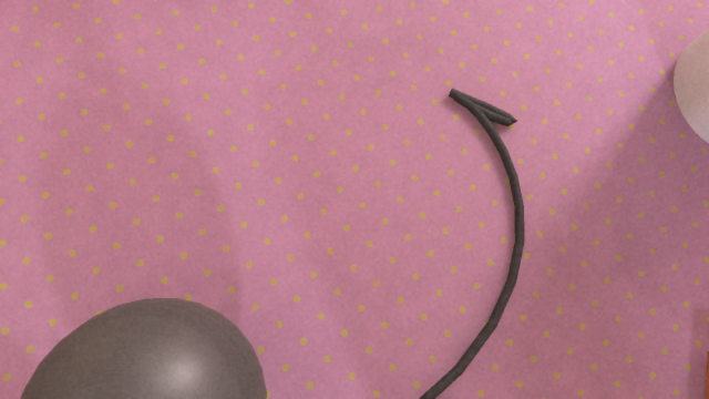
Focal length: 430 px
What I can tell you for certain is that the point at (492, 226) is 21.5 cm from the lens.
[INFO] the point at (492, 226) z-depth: 21.5 cm
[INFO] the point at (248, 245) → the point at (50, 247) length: 8.7 cm
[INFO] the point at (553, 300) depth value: 21.1 cm
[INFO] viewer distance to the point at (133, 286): 19.3 cm
